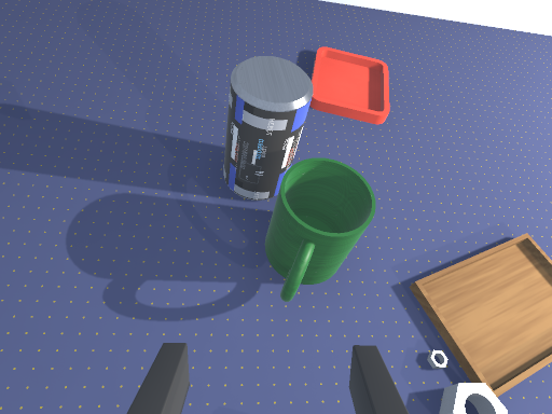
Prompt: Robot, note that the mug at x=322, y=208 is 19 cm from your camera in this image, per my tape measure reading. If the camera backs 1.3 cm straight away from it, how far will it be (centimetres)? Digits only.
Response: 20.3

